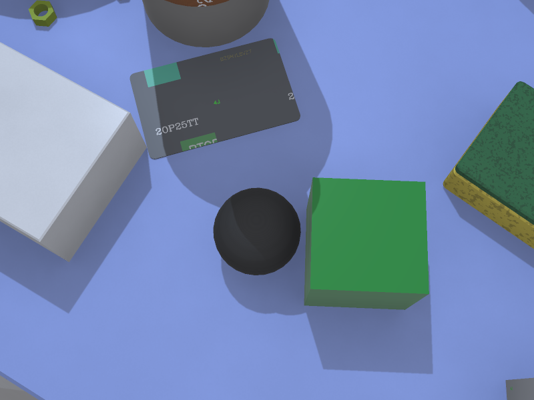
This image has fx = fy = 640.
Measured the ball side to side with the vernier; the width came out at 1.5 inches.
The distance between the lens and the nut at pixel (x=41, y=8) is 13.6 inches.
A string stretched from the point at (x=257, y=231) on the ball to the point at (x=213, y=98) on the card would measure 3.7 inches.
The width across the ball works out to 1.5 inches.
